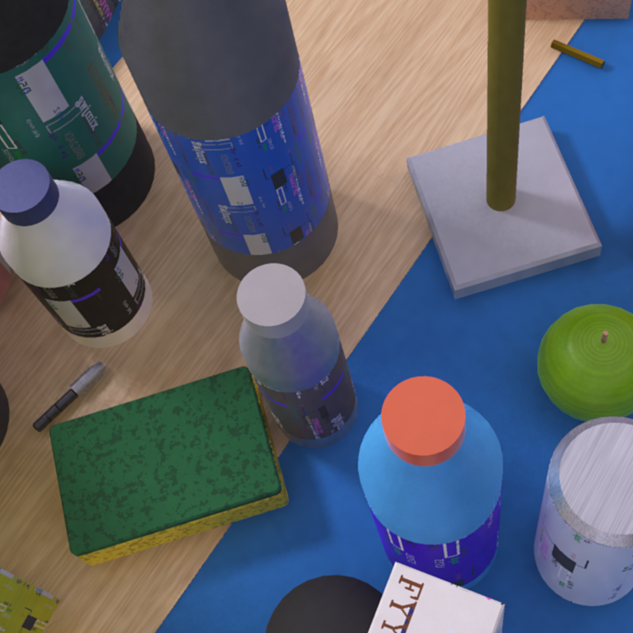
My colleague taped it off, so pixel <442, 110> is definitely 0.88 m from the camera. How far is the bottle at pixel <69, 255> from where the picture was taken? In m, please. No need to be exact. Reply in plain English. The depth is 0.72 m.
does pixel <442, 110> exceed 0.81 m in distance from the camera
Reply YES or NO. YES
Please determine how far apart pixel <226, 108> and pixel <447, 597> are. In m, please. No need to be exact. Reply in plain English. I get 0.31 m.
